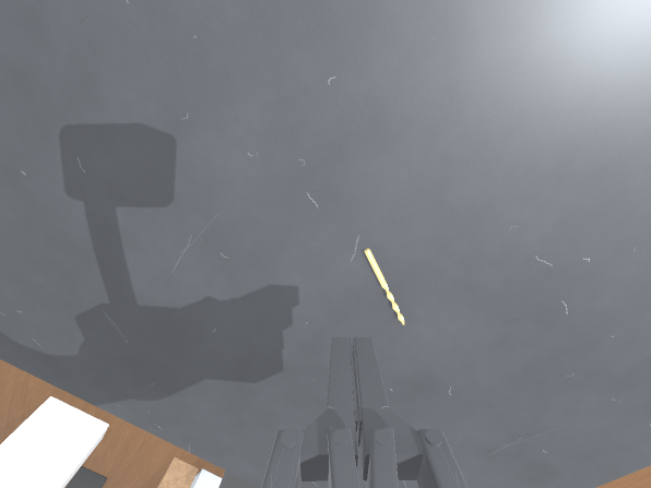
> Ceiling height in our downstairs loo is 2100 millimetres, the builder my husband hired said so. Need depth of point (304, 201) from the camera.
176 millimetres
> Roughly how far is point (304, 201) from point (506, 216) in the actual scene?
106 millimetres
